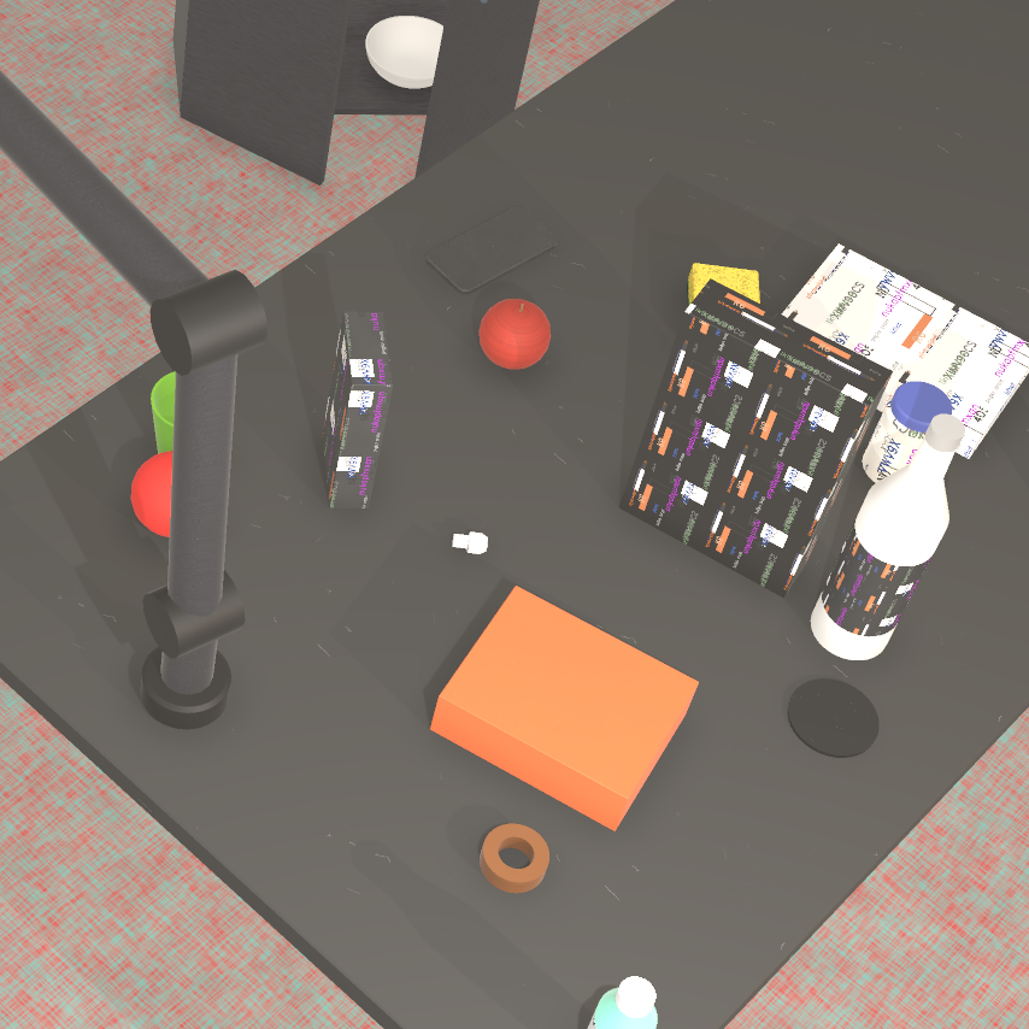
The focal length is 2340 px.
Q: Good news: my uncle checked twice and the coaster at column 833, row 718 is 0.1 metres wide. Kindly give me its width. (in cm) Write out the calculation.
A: Physical size ≈ 10.0 cm (given)
Answer: 10.0 cm
